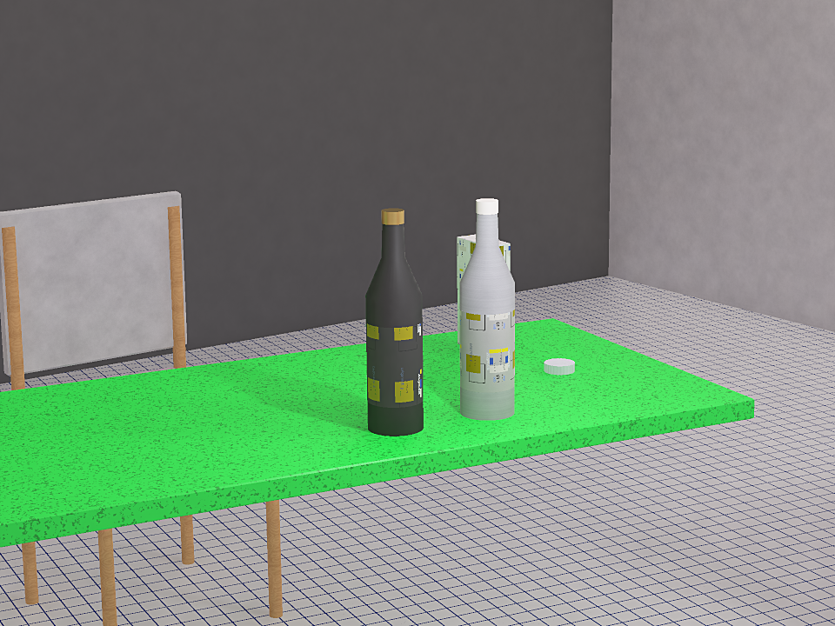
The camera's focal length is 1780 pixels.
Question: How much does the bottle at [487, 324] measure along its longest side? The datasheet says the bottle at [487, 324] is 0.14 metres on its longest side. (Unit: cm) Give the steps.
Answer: Physical span = 14.0 cm, as given
No estimate is needed, so the answer is 14.0 cm.
